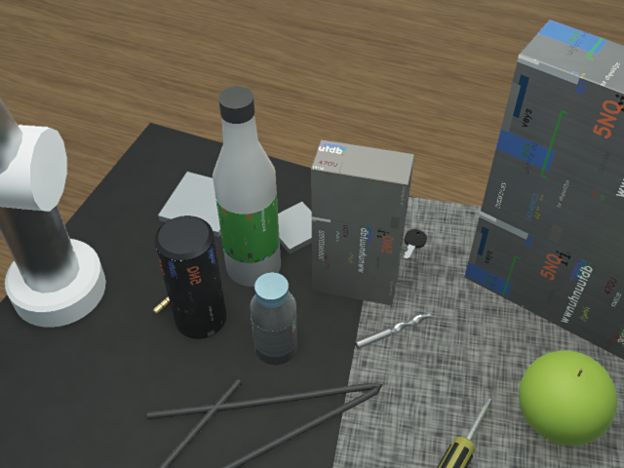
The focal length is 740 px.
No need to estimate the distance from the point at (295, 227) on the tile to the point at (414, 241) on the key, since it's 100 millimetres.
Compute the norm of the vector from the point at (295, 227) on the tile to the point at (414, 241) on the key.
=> 100 millimetres
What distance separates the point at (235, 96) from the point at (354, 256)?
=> Around 149 millimetres
